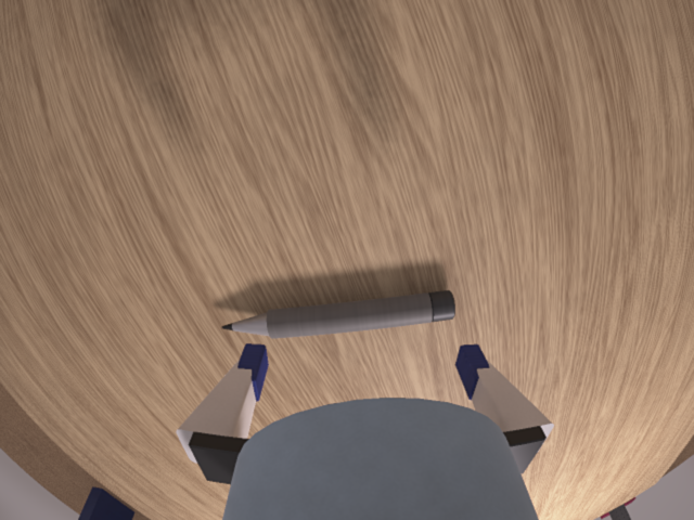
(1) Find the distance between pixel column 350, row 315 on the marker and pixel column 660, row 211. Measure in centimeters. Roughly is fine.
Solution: around 24 cm
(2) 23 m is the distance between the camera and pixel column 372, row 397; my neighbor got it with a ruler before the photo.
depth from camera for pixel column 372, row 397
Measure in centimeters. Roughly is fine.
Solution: It looks closer to 23 cm, so I'd double-check that 23 m.
